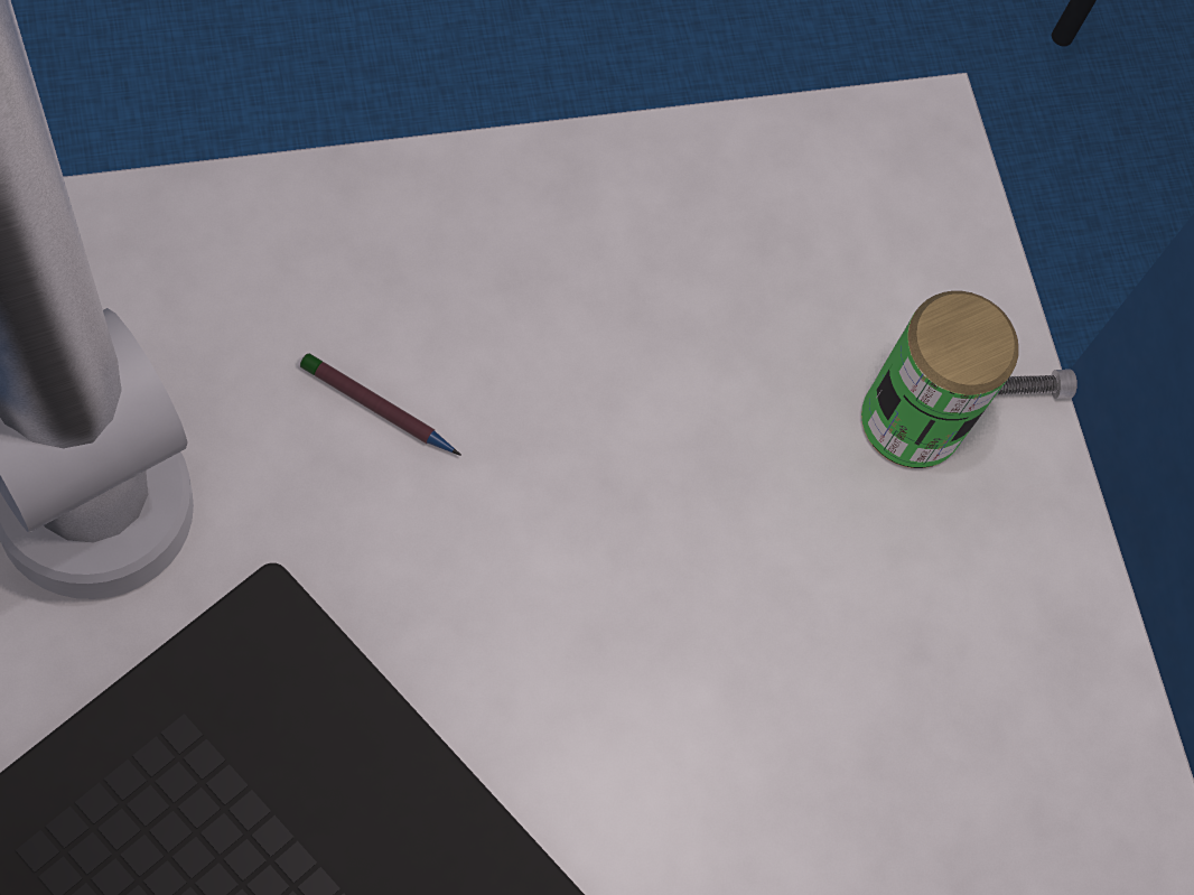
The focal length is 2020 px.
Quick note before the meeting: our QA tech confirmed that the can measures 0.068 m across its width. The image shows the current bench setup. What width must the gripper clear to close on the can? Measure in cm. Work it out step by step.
Actual size = 6.8 cm (as stated)
So the width is 6.8 cm.
